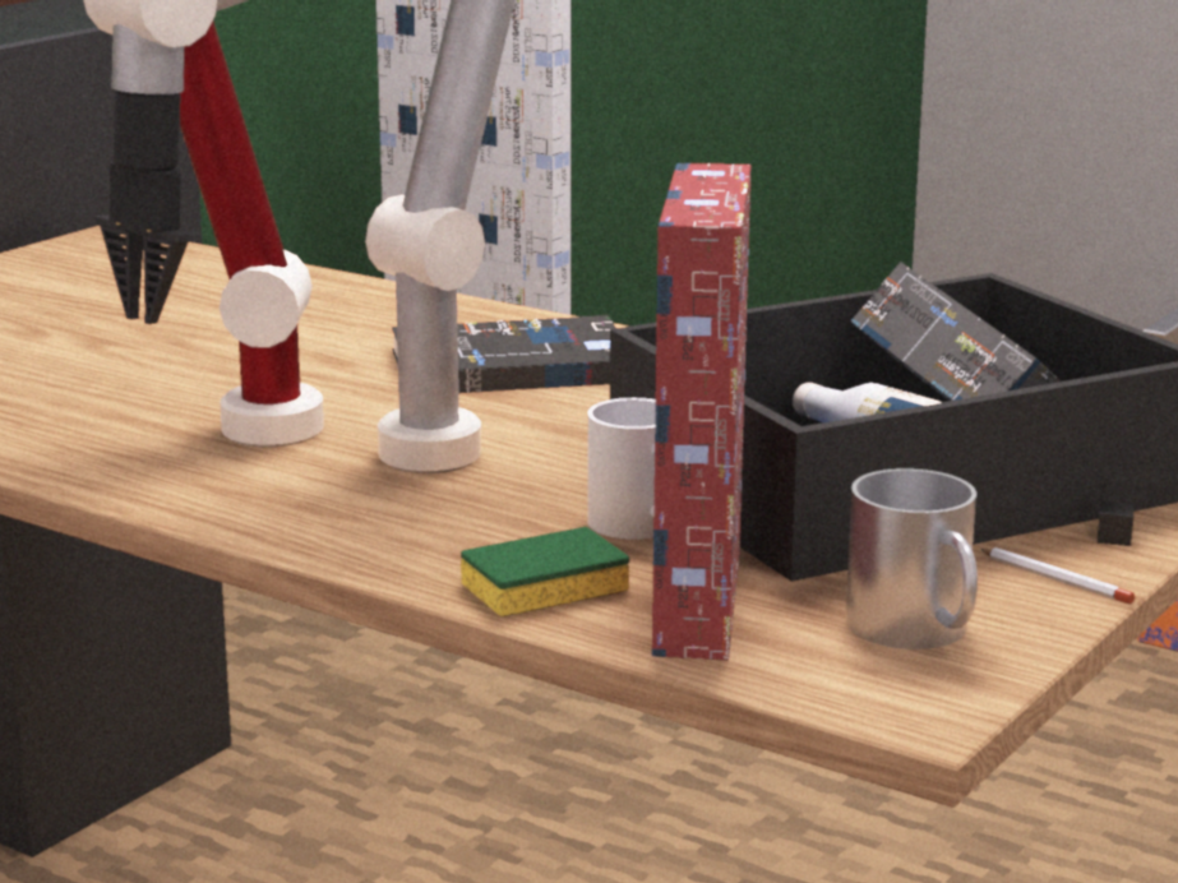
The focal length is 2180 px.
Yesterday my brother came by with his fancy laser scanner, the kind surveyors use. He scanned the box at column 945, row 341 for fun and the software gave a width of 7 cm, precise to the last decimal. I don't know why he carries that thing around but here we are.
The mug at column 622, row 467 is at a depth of 174 cm.
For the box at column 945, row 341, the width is 7 cm.
